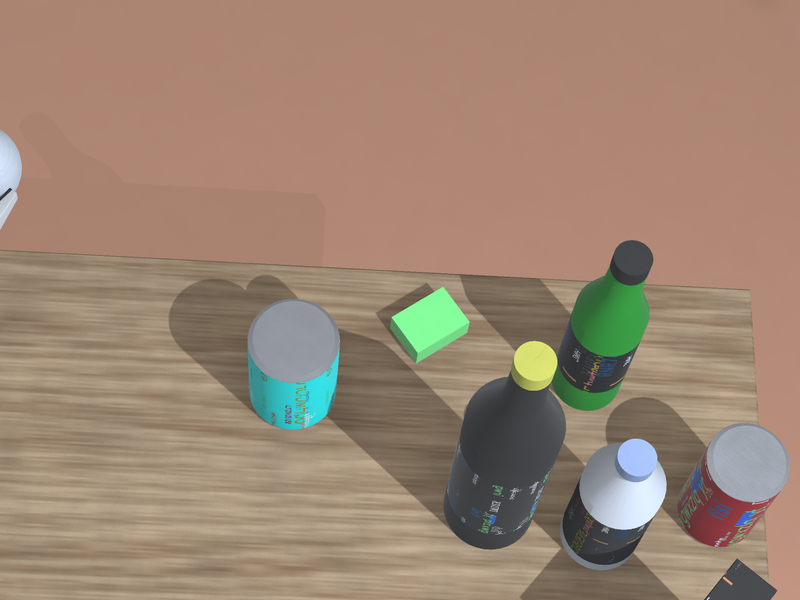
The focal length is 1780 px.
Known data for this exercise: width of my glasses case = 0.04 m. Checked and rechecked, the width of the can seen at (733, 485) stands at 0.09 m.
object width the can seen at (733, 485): 0.09 m
